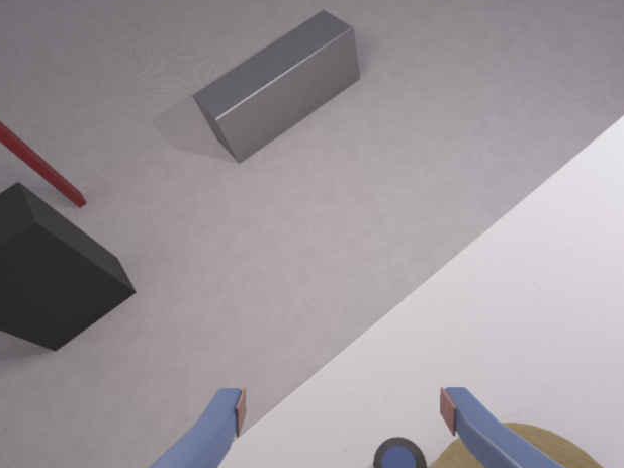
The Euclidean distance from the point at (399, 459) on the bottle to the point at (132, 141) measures 2125 mm.
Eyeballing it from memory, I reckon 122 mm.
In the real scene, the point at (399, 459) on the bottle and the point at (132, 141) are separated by 2125 mm, point to point.
